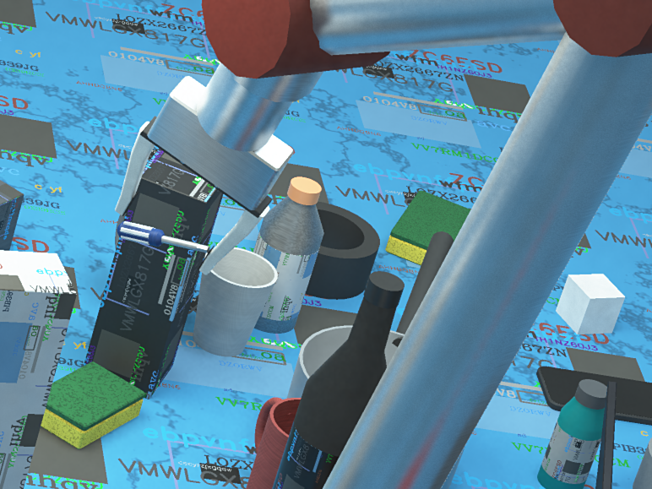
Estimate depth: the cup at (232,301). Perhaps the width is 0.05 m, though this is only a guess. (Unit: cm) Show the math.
Actual span: about 6.0 cm
Endpoints: (200, 288), (258, 315)
Span in pixels = sqrt((258 - 200)^2 + (315 - 288)^2) = 64 px
Focal length: about 3440 px
Depth = focal length * actual span / span in pixels = 3440 * 6.0 / 64 = 322.5 cm
